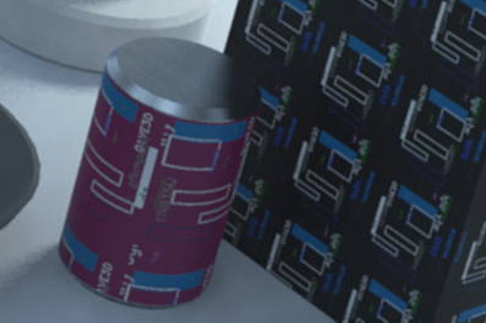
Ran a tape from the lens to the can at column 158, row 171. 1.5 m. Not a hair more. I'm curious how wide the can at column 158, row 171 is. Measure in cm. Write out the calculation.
Distance ≈ 150.0 cm (your figure)
Endpoints: (83, 153), (233, 193)
Size in the image = √((233 − 83)² + (193 − 153)²) = 155 px
Focal length ≈ 3350 px
Actual size = distance × size in the image / focal length = 150.0 × 155 / 3350 = 6.9 cm
